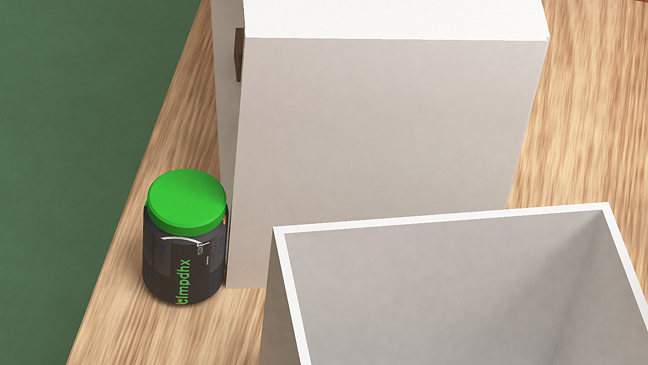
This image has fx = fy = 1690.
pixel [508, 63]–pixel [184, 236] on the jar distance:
0.3 metres.
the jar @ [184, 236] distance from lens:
1.4 metres.
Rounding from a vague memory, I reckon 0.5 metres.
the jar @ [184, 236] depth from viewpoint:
1.4 metres.
